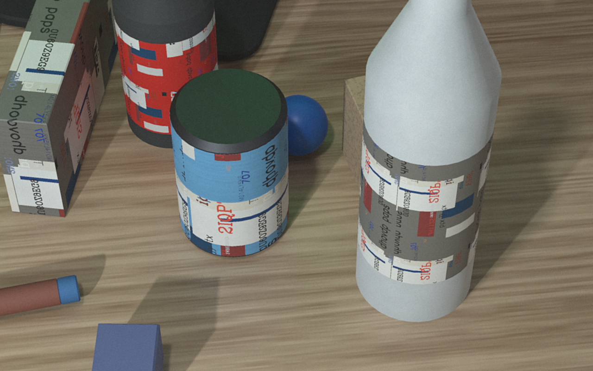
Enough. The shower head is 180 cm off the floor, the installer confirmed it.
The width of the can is 7.2 cm.
